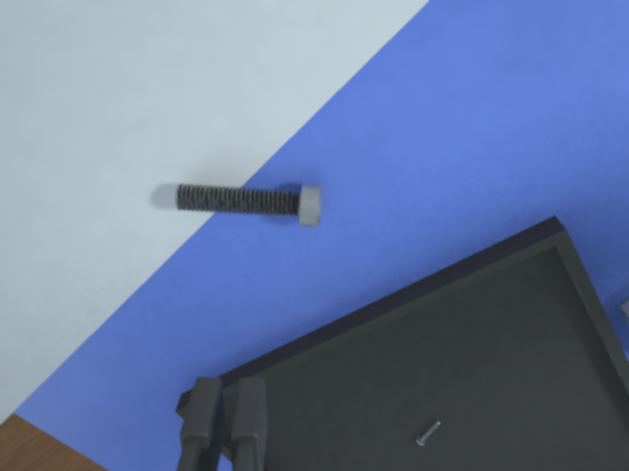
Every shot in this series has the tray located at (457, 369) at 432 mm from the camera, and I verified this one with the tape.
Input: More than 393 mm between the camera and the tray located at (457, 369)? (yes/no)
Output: yes
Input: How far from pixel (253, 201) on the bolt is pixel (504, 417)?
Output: 314 mm
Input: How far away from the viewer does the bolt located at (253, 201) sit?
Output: 338 mm
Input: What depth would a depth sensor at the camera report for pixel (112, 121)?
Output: 336 mm
